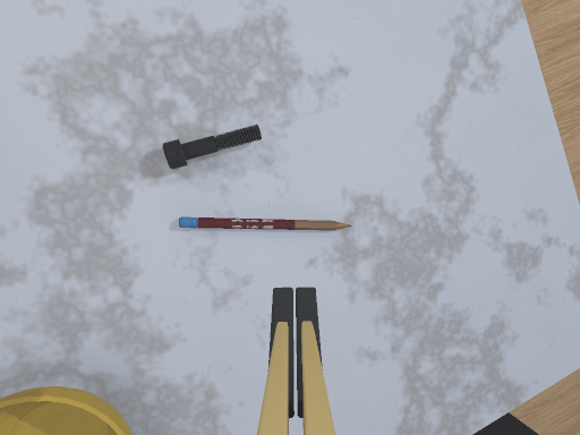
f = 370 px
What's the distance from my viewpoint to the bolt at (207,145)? 25 cm
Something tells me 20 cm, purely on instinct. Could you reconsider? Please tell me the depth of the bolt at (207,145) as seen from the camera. 25 cm
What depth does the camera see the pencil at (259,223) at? 27 cm
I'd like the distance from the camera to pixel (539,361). 34.3 cm
